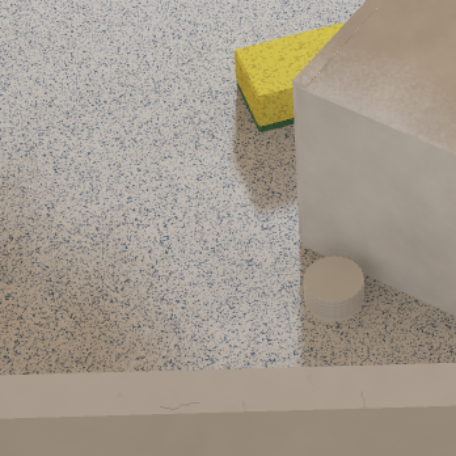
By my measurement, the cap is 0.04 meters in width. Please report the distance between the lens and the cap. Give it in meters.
1.18 meters

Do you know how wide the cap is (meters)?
0.04 meters

